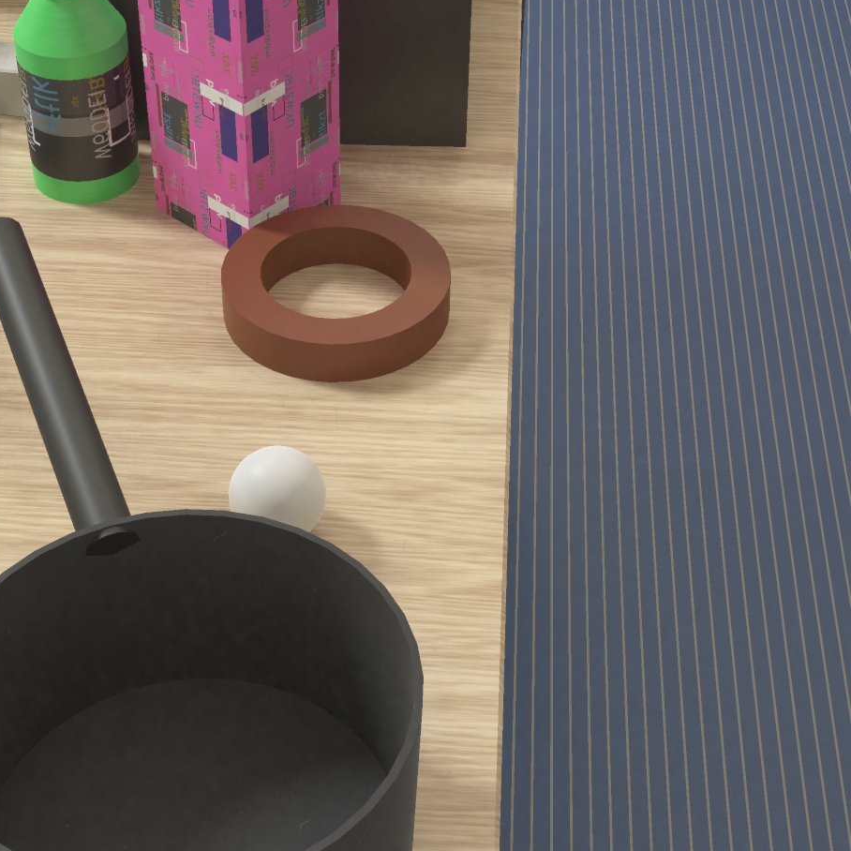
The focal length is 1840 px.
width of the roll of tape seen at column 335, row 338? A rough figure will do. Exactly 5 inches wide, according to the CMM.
5 inches, as you mentioned.
